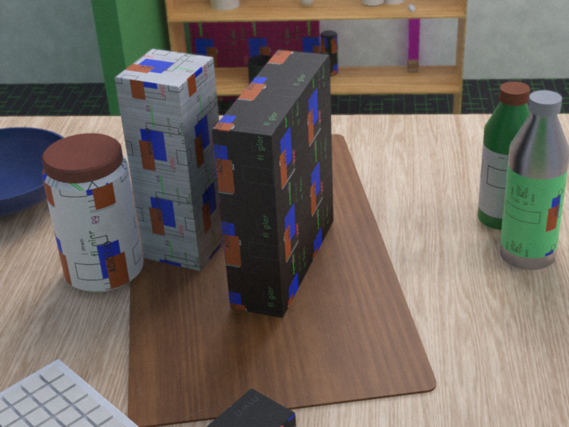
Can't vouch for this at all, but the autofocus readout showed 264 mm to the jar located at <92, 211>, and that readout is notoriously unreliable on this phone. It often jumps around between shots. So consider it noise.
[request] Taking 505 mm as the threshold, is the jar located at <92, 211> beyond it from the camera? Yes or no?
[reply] yes
